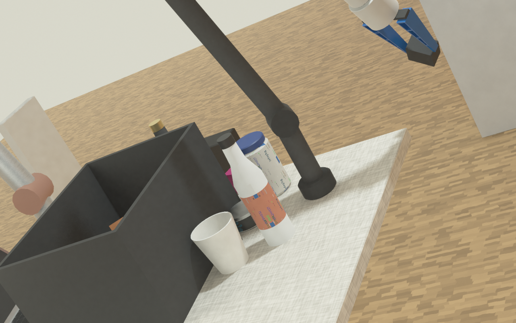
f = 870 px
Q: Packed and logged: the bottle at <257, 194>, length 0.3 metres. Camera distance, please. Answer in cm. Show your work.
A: Real span ~ 30.0 cm (as stated)
Edges: (222, 135), (285, 242)
Apparent span = sqrt((285 - 222)**2 + (242 - 135)**2) = 124 px
Depth = focal length * real span / apparent span = 870 * 30.0 / 124 = 210.5 cm
